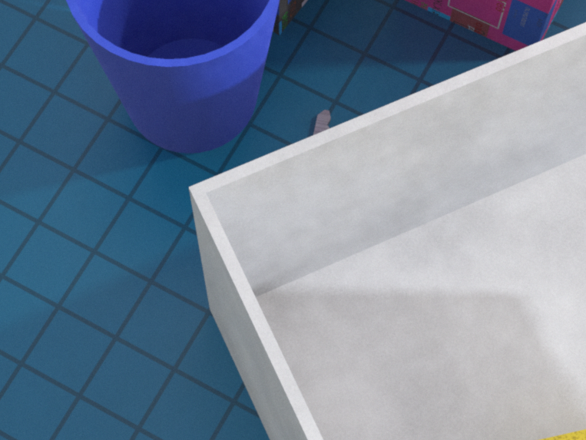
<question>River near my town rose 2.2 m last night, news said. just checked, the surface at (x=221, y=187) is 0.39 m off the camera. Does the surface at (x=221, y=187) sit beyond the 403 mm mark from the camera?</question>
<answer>Nope.</answer>
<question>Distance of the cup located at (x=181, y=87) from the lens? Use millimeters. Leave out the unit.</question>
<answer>451</answer>
